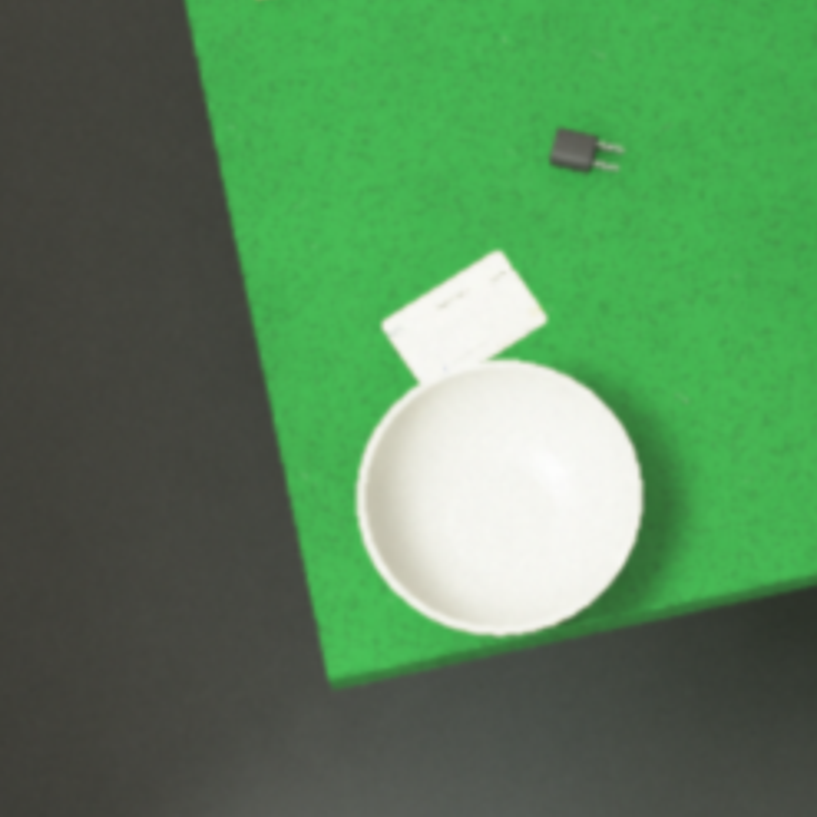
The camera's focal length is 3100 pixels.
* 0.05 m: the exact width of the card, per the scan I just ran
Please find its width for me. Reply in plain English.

0.05 m, as you mentioned.

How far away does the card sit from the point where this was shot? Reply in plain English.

The depth is 1.91 m.

